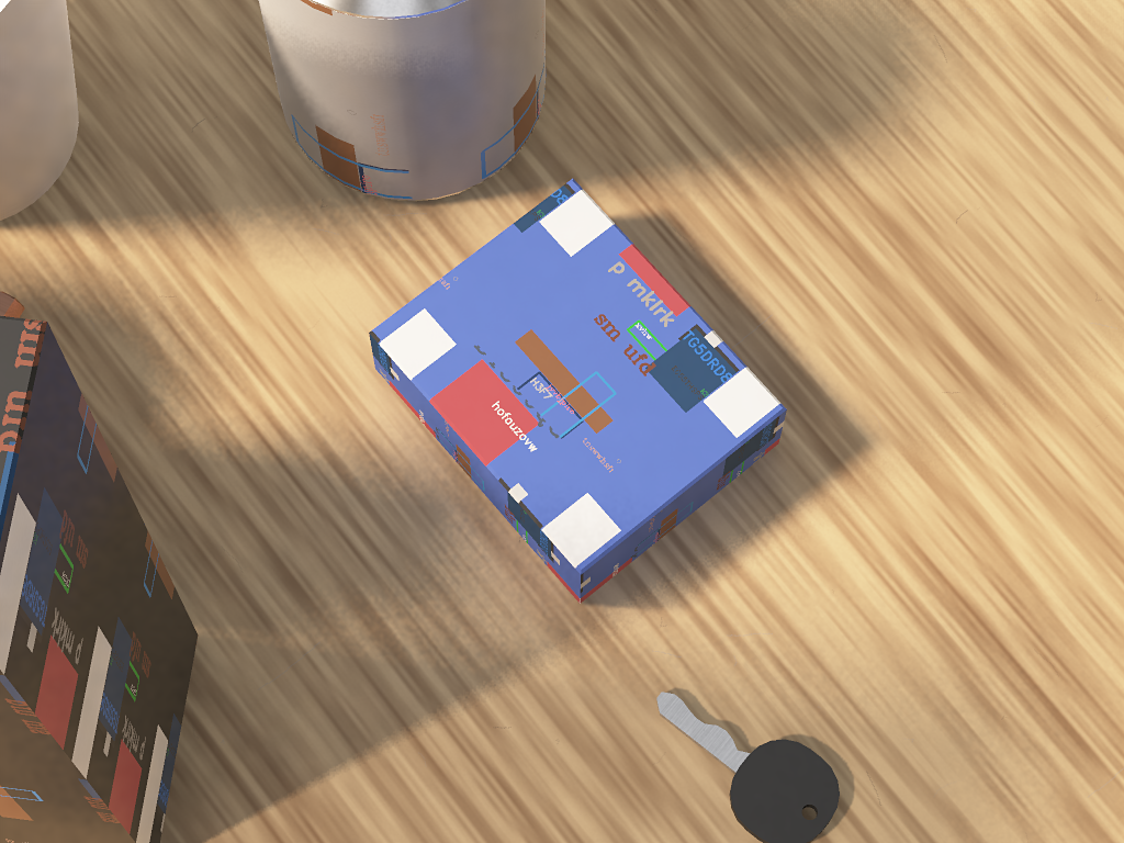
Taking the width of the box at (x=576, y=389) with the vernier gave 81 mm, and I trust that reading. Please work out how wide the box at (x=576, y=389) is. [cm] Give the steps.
Actual size: about 8.1 cm (given)
There's nothing to calculate: the width is 8.1 cm.
